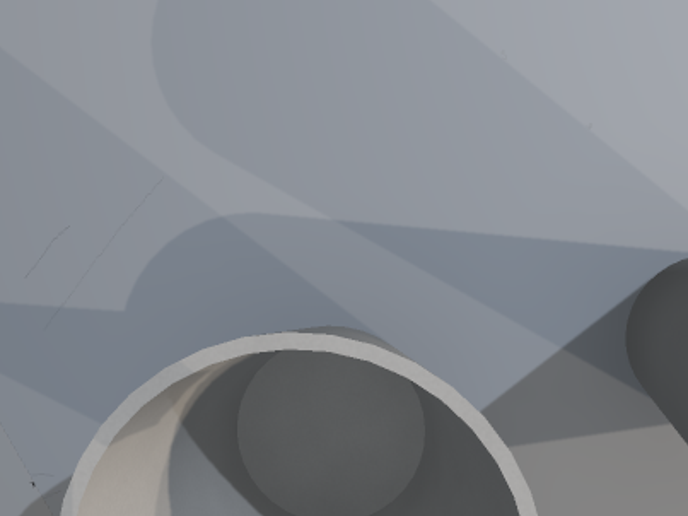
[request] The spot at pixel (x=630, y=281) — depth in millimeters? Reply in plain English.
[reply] Its depth is about 269 millimetres.
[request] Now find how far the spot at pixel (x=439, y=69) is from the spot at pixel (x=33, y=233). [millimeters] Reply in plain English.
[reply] Somewhere around 130 millimetres.
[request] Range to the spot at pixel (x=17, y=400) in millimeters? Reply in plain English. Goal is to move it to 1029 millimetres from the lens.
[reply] 278 millimetres or so.
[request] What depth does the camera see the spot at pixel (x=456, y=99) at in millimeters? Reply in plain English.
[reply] Roughly 268 millimetres from the viewpoint.
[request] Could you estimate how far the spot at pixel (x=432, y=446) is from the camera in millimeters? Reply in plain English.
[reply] Roughly 256 millimetres from the viewpoint.
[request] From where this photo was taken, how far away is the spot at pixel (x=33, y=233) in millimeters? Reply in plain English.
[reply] The spot at pixel (x=33, y=233) sits about 275 millimetres away.
